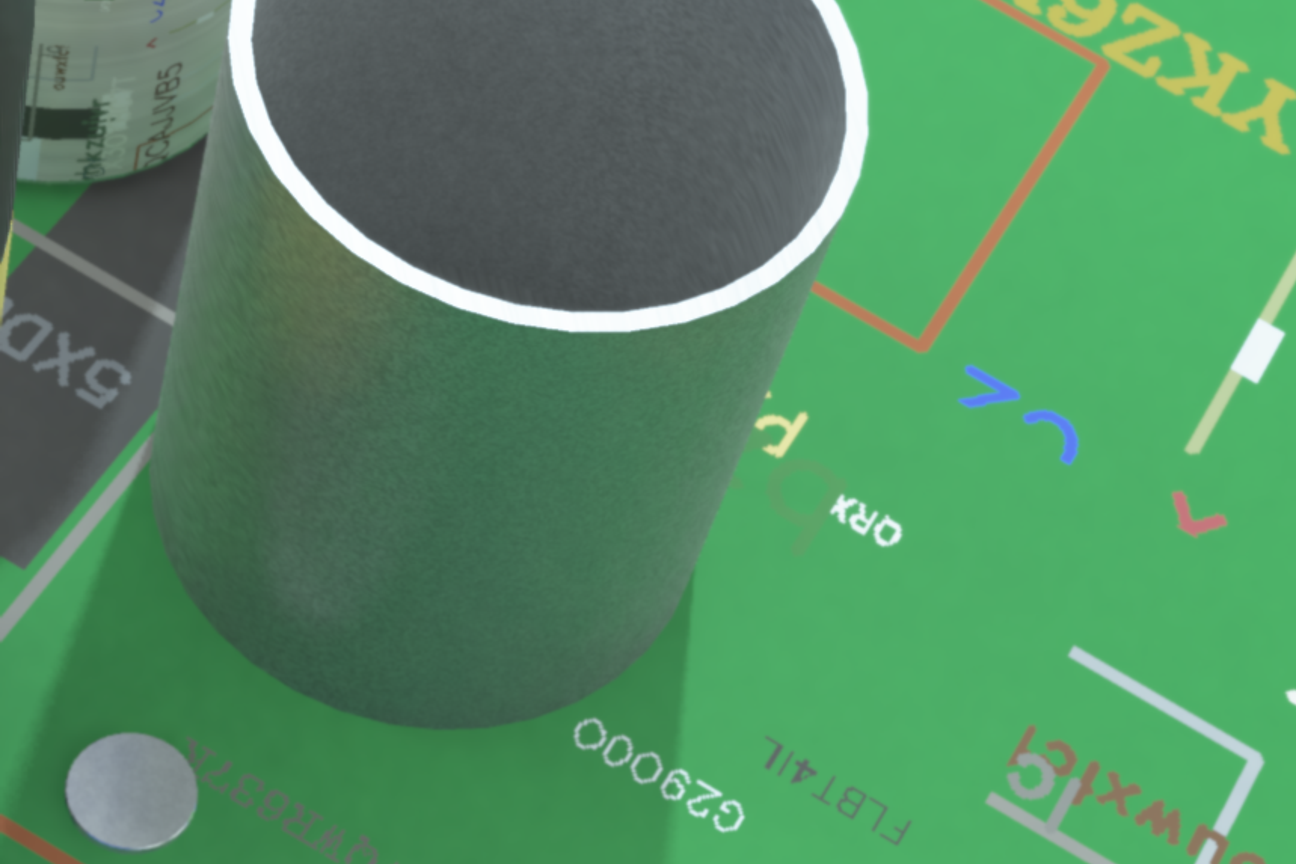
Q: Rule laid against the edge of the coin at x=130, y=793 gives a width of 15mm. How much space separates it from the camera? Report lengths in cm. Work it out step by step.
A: Physical size ≈ 1.5 cm (given)
Edges: (65, 793), (196, 793)
Apparent size = 196 - 65 = 131 px
Focal length ≈ 3640 px
Depth = focal length × physical size / apparent size = 3640 × 1.5 / 131 = 41.7 cm
